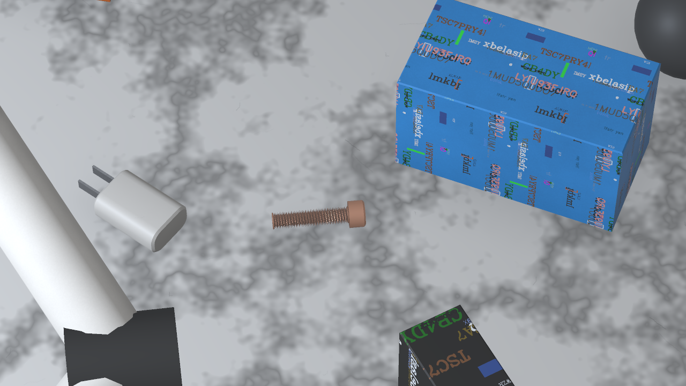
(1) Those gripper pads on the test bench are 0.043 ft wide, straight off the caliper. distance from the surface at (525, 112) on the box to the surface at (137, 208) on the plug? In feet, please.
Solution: 0.7 ft
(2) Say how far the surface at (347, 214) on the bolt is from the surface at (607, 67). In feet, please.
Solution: 0.6 ft
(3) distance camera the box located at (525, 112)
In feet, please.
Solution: 4.8 ft
